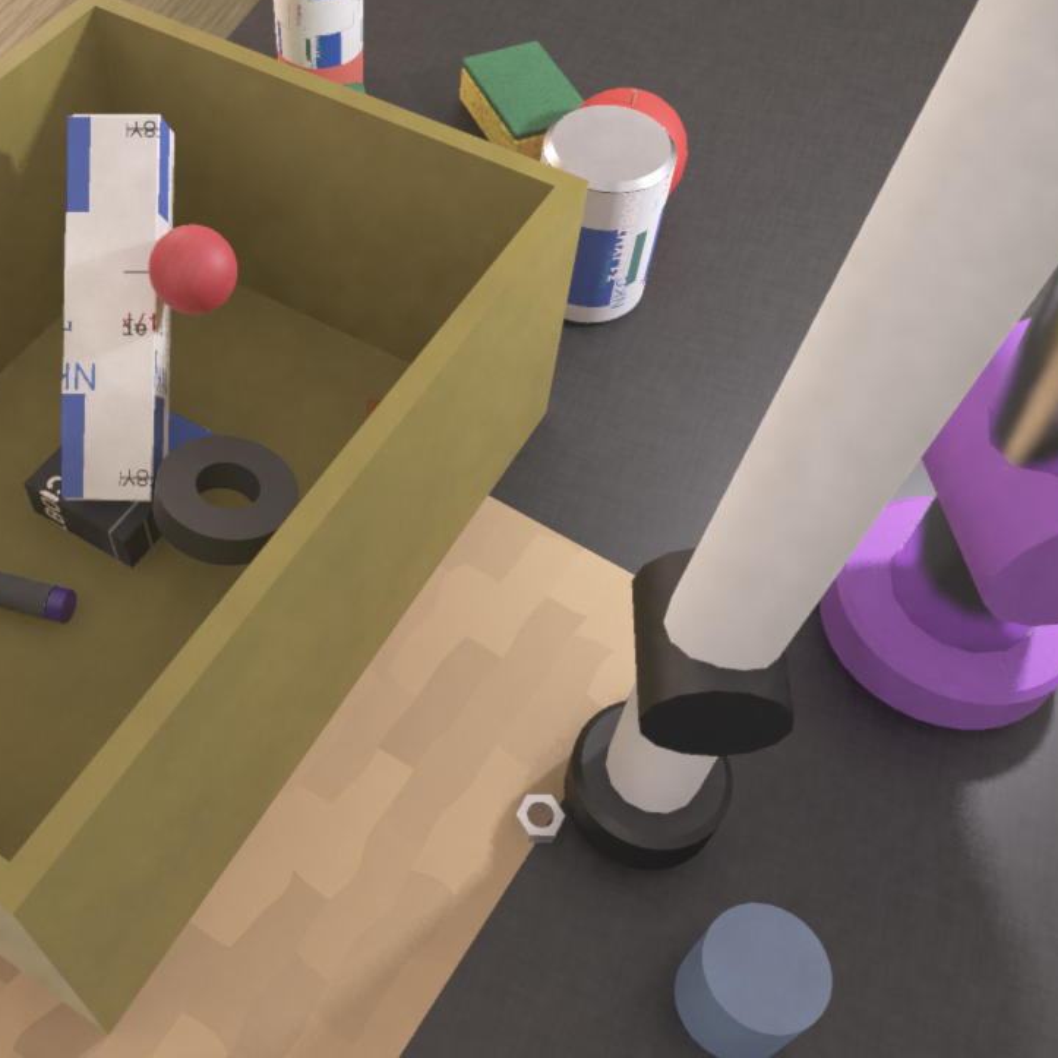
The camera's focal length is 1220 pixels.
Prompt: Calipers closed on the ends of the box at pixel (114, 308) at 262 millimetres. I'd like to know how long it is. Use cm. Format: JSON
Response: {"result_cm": 26.2}

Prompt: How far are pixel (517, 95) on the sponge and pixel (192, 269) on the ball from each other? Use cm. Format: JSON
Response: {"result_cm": 49.2}

